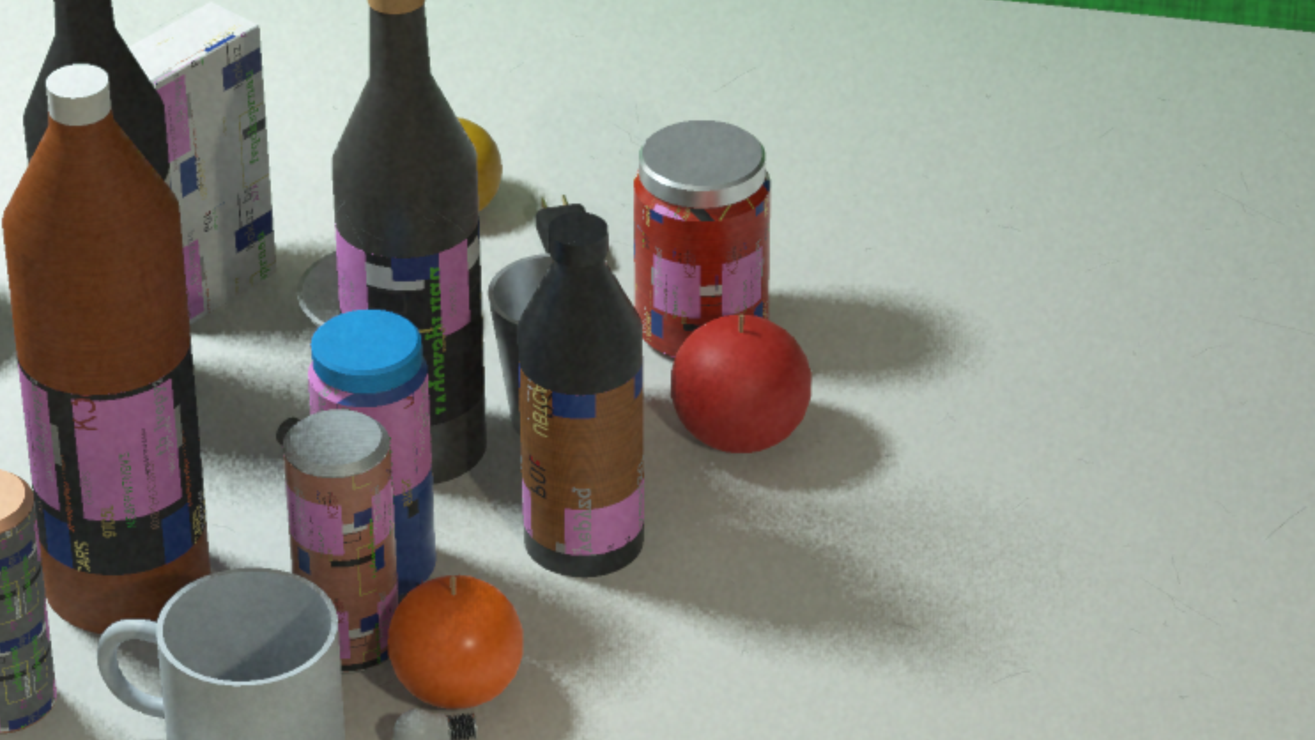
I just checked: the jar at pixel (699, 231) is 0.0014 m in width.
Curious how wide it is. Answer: About 0.07 m, going by the photo. Is 0.0014 m a typo?
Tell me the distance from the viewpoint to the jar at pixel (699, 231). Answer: About 2.17 m.
